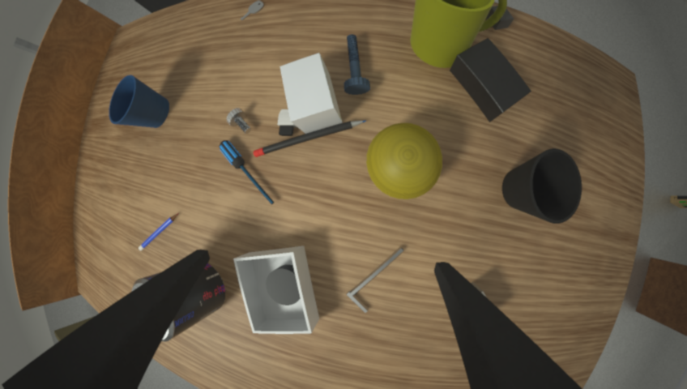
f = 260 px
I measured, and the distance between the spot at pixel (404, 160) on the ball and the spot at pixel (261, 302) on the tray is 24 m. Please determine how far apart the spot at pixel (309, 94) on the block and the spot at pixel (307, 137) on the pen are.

Roughly 5.5 cm.

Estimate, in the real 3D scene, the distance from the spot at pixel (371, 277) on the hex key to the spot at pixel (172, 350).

Looks like 38 cm.

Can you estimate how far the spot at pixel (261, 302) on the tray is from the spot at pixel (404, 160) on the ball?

That 24 m doesn't fit this picture. I'd estimate 23.7 cm.

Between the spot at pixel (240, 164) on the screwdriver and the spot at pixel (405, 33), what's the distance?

I'd say 25.8 cm.

